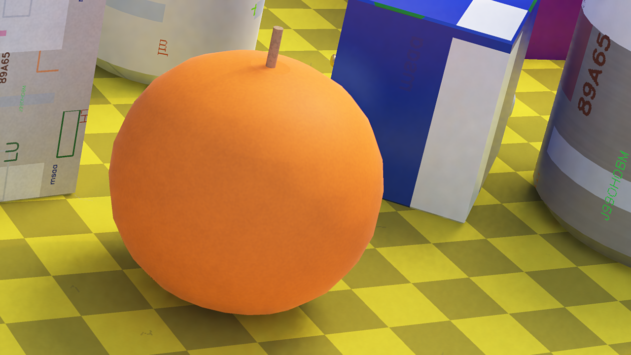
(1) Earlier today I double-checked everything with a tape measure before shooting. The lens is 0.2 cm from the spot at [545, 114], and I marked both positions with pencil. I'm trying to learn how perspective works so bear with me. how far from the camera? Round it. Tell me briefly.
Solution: That 0.2 cm doesn't fit this picture. I'd estimate 61 cm.
